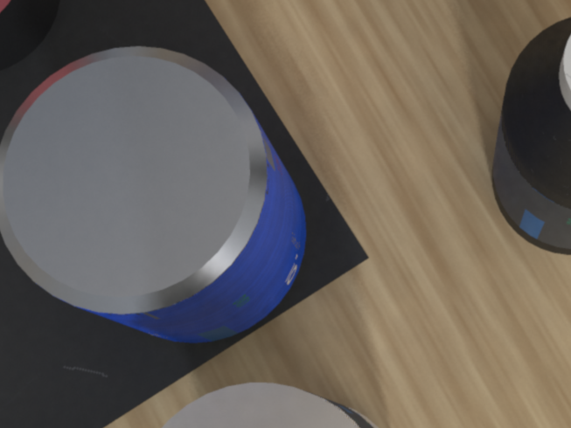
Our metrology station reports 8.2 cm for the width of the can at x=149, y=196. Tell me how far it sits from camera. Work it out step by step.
True size ≈ 8.2 cm (from the question)
Edge pixels: (108, 318), (202, 63)
Size in pixels = sqrt((202 - 108)^2 + (318 - 63)^2) = 272 px
Focal length ≈ 1300 px
Distance from the camera = focal length * true size / size in pixels = 1300 * 8.2 / 272 = 39.2 cm
